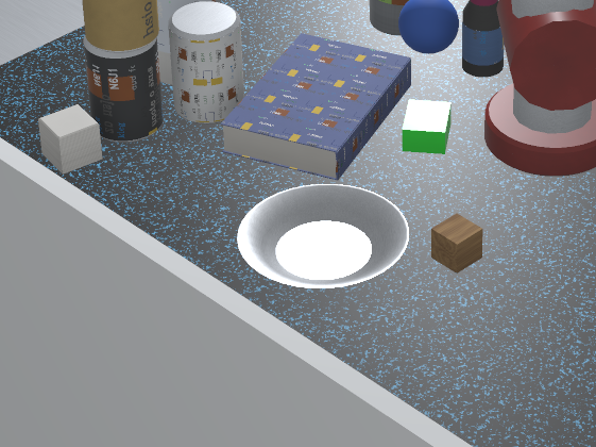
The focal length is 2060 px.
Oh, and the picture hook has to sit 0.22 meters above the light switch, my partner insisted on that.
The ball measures 0.06 meters across.
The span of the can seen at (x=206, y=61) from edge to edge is 0.07 meters.
